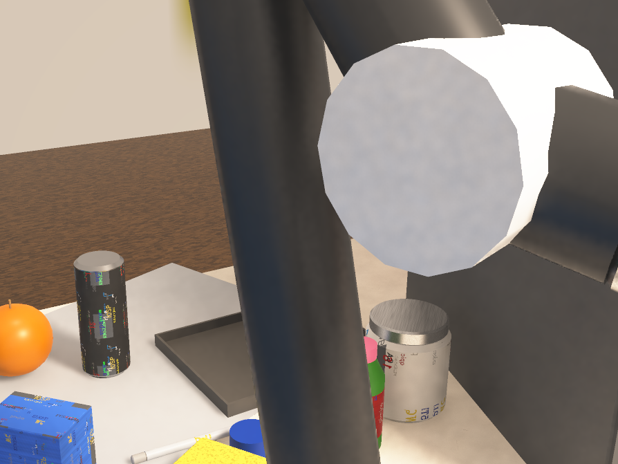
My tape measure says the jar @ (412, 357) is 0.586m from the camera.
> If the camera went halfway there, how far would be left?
0.293m
